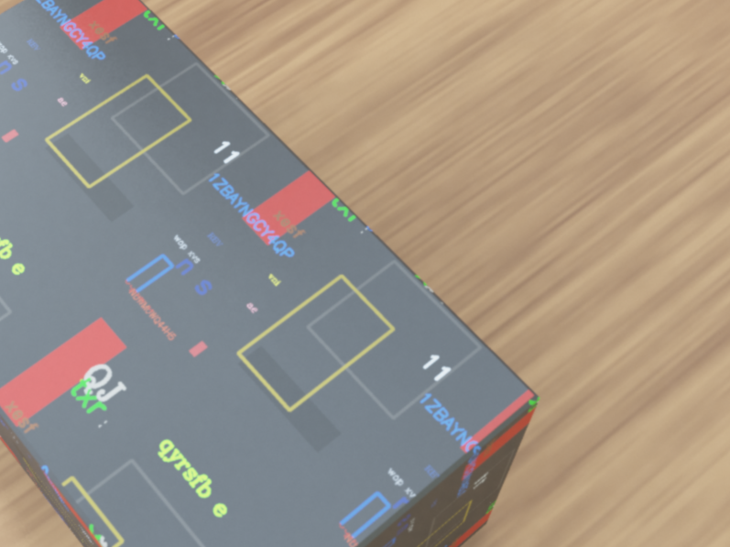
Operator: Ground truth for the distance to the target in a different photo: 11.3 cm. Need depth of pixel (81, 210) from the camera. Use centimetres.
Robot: 20.9 cm
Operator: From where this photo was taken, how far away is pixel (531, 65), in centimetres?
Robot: 31.7 cm
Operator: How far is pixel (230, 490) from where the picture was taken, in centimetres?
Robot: 18.6 cm
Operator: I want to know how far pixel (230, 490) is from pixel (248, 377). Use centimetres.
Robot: 1.9 cm
